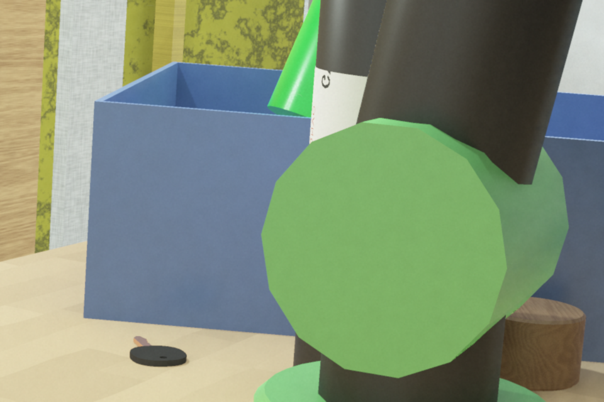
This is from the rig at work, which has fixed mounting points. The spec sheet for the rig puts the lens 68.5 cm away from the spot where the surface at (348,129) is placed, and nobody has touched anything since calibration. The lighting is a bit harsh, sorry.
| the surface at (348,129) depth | 68.5 cm. |
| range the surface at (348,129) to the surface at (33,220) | 128.6 cm. |
